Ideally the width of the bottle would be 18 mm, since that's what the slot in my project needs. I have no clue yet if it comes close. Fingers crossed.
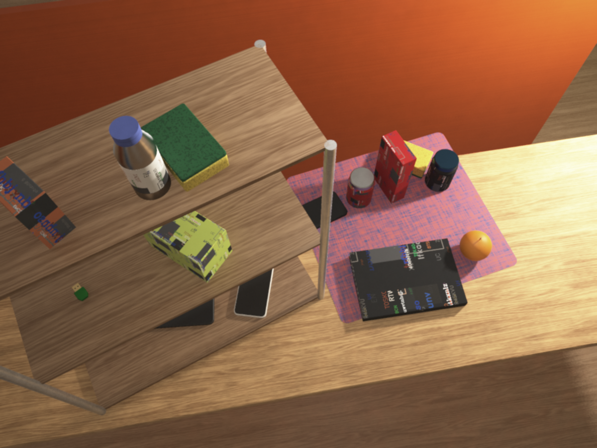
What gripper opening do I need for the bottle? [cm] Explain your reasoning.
Depth: about 55.3 cm
Edge pixels: (121, 166), (157, 148)
Apparent span = sqrt((157 - 121)^2 + (166 - 148)^2) = 40 px
Focal length: about 520 px
Actual span = depth * apparent span / focal length = 55.3 * 40 / 520 = 4.3 cm
